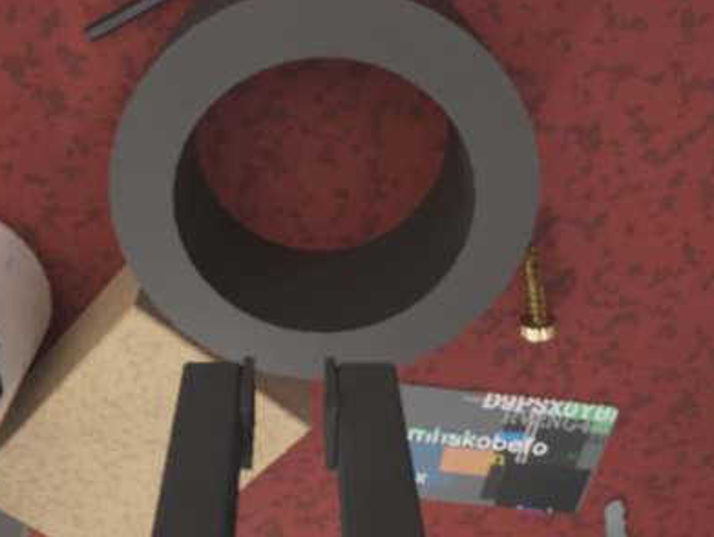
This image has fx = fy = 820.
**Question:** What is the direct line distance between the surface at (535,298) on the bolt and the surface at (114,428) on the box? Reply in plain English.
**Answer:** A string stretched from the surface at (535,298) on the bolt to the surface at (114,428) on the box would measure 139 mm.

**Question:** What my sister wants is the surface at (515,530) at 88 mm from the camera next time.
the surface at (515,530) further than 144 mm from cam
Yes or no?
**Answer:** yes

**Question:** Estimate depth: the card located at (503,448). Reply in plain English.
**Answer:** In camera coordinates, the card located at (503,448) has a depth of 312 mm.

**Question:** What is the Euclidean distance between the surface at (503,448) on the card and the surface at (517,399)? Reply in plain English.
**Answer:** The vector from the surface at (503,448) on the card to the surface at (517,399) has a length of 23 mm.

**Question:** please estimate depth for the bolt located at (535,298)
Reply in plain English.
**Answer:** The bolt located at (535,298) sits 272 mm from the camera.

